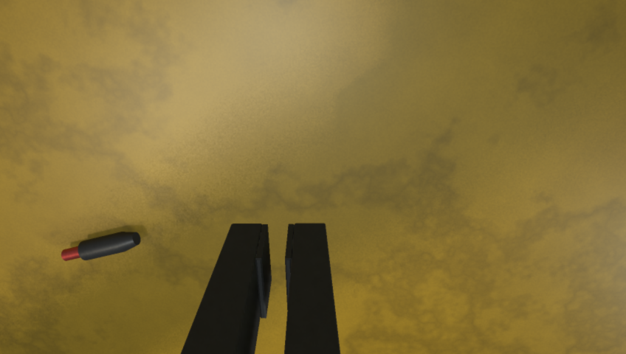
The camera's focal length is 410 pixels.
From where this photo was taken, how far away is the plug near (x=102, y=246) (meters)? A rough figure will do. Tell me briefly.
0.18 meters or so.
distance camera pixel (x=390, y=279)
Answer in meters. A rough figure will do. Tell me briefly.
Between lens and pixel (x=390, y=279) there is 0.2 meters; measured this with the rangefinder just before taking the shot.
0.2 meters, going by the figure you gave.
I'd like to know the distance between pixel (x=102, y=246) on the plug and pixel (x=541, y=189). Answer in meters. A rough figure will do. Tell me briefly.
0.19 meters
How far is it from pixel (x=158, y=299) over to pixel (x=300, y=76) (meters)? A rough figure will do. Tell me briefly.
I get 0.14 meters.
